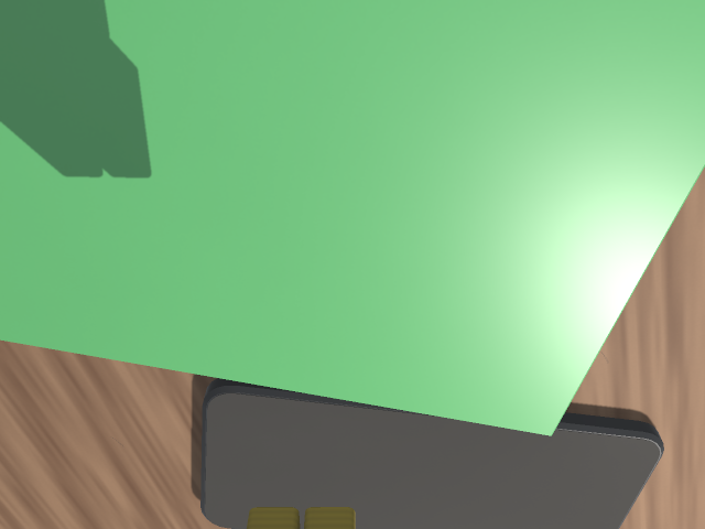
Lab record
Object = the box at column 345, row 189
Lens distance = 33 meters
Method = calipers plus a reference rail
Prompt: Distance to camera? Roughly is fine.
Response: Roughly 0.16 meters. The 33 meters figure must have the wrong number or unit.

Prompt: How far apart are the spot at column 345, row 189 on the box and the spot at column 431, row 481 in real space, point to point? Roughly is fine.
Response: approx 0.14 meters

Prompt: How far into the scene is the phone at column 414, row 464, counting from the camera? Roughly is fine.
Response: Roughly 0.24 meters.

